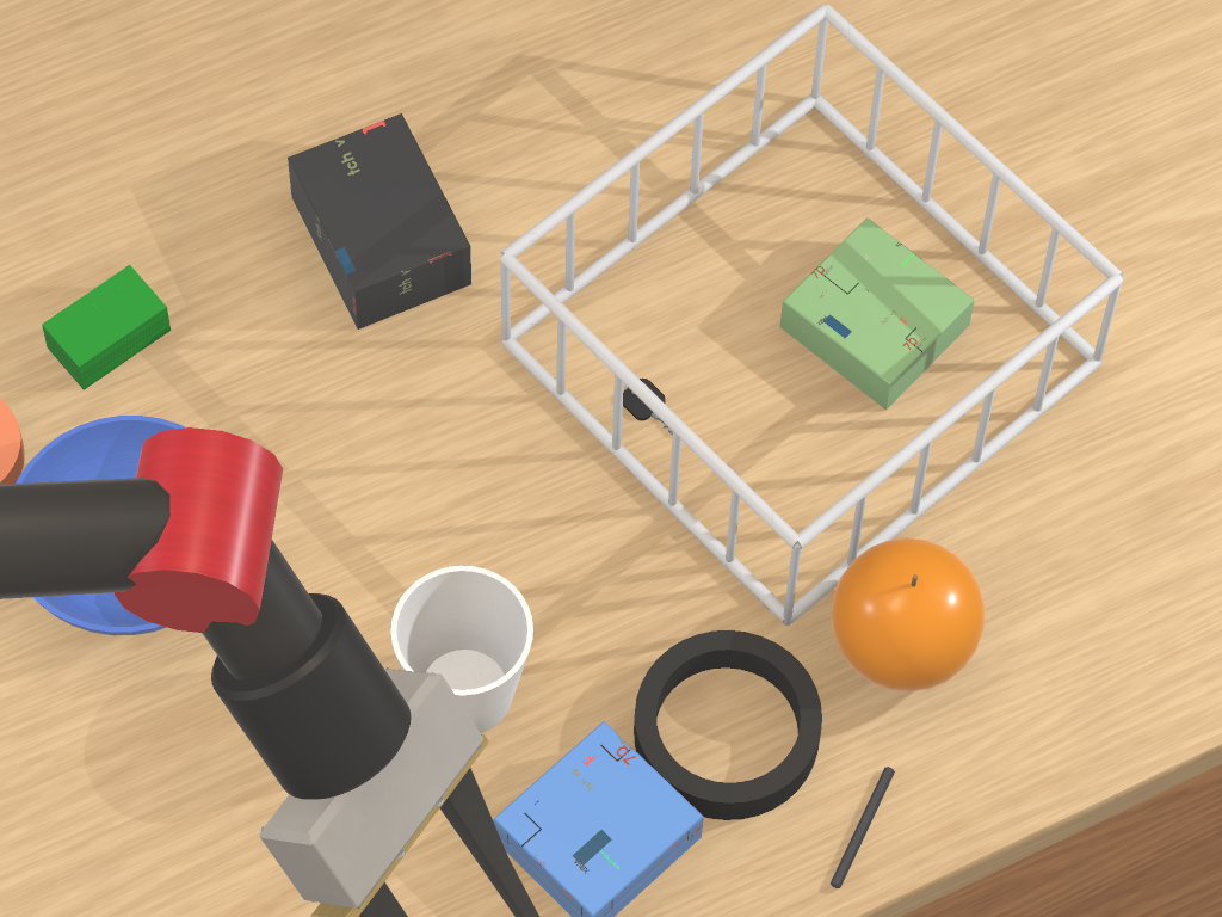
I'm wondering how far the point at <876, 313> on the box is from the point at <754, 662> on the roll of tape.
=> Estimated: 0.22 m.
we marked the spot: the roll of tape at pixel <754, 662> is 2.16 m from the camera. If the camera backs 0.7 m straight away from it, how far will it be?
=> That comes to 2.86 m.
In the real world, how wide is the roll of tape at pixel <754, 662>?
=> 0.1 m
